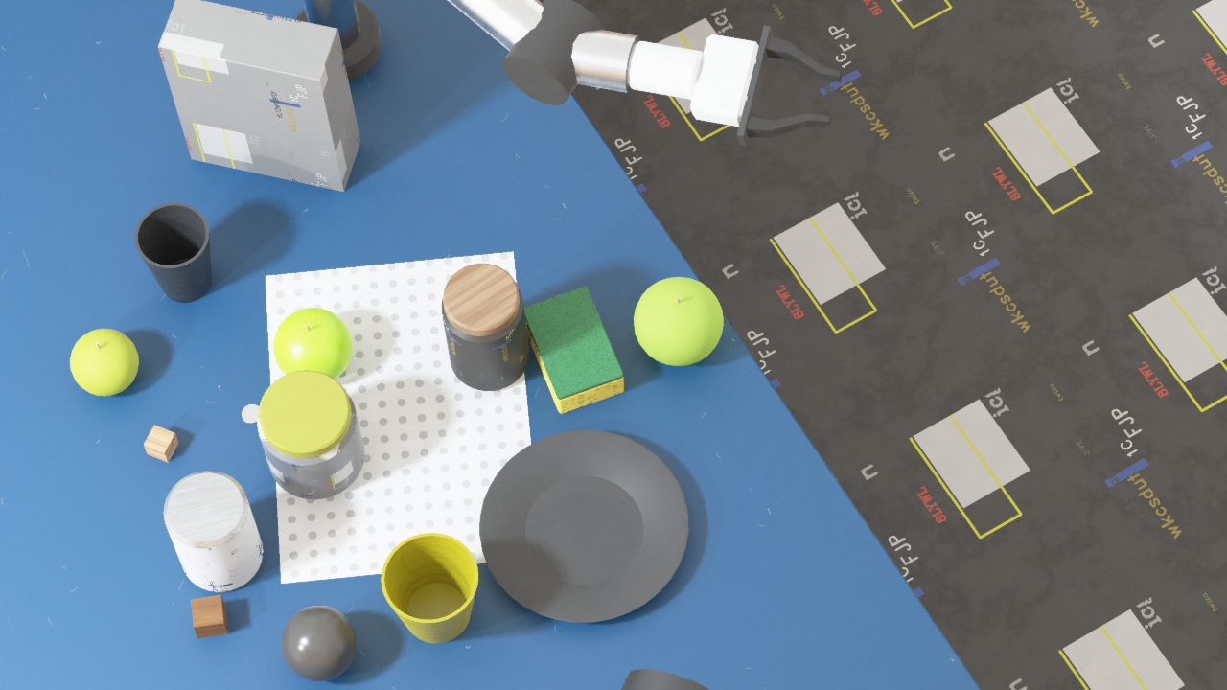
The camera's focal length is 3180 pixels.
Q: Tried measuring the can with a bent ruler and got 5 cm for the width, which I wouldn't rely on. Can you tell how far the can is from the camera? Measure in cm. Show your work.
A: Actual size ≈ 7.3 cm
Edge pixels: (173, 544), (253, 518)
Apparent size = √((253 − 173)² + (544 − 518)²) = 84 px
Depth = focal length × actual size ÷ apparent size = 3180 × 7.3 ÷ 84 = 276.4 cm
